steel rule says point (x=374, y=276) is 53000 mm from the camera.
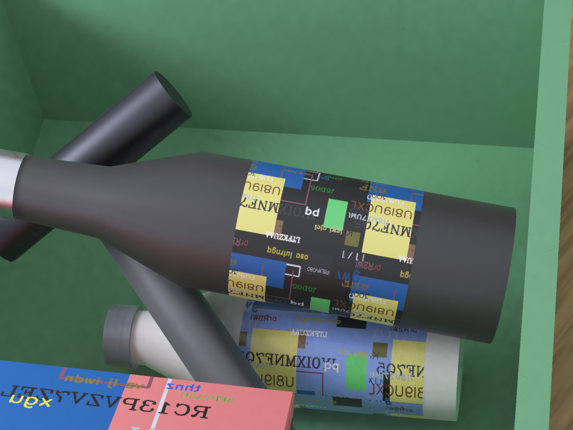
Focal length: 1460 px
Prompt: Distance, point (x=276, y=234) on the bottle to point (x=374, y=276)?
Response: 44 mm

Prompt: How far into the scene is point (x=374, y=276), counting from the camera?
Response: 53000 mm can't be right. It looks like about 607 mm.

